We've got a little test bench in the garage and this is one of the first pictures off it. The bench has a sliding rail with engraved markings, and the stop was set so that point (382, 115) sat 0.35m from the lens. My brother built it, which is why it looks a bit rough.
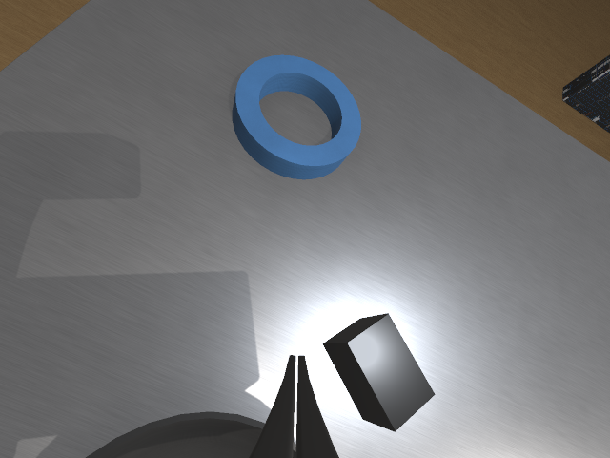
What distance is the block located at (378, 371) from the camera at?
0.211m from the camera.
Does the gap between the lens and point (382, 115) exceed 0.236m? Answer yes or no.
yes
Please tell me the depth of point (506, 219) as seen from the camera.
Depth: 0.359m.
